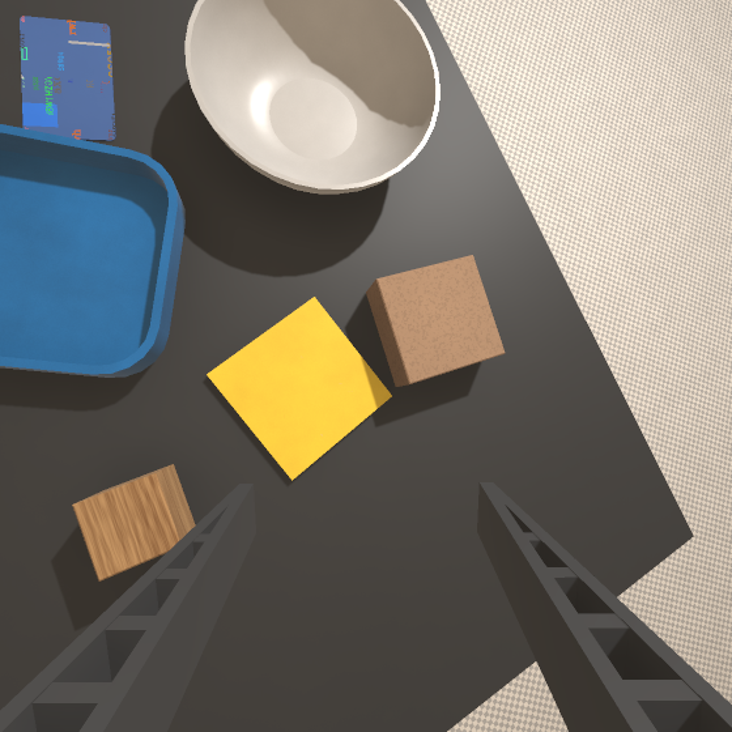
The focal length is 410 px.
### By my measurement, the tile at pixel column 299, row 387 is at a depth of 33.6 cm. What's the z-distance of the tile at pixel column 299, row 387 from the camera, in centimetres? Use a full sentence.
The distance from the camera to the tile at pixel column 299, row 387 is 33.6 cm.

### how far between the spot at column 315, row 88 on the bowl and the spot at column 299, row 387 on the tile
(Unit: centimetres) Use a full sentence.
Measured point to point, the spot at column 315, row 88 on the bowl and the spot at column 299, row 387 on the tile are 27 cm apart.

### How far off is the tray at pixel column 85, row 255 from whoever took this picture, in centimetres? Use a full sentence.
The tray at pixel column 85, row 255 sits 31.5 cm from the camera.

